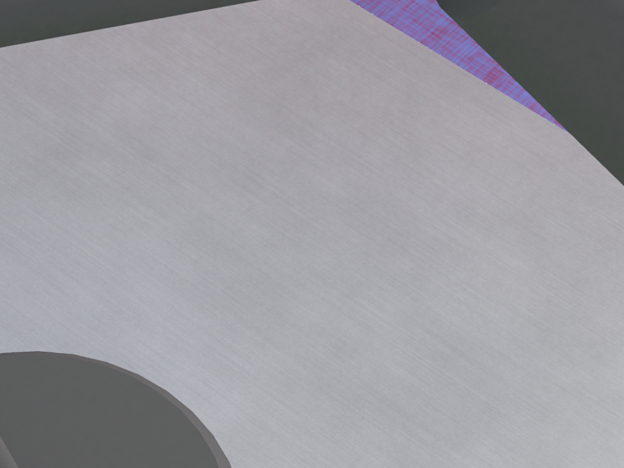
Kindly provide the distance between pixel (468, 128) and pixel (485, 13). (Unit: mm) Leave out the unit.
303
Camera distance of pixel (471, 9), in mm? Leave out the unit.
384
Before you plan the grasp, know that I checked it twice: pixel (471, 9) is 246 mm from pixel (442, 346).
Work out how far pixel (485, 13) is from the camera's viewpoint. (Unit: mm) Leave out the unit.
380
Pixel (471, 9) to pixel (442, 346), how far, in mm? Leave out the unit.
246
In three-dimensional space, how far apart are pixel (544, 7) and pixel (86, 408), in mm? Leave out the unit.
236
